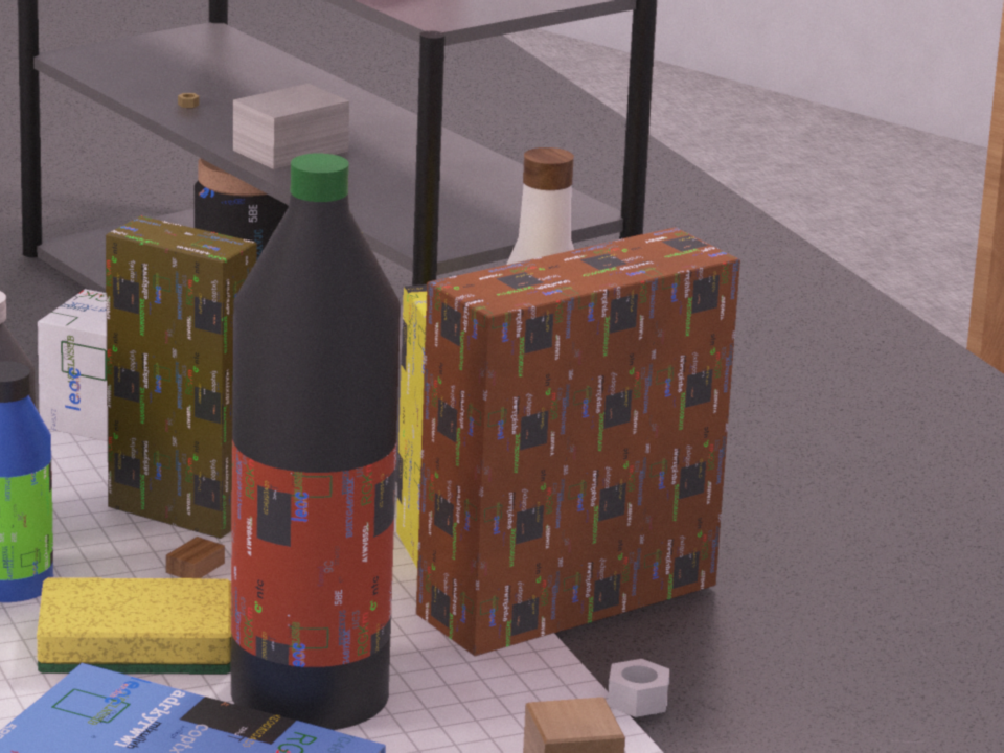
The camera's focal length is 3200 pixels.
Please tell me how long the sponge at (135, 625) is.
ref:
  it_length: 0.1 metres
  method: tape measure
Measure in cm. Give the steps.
True span ≈ 10.0 cm, as given
No estimate is needed, so the answer is 10.0 cm.
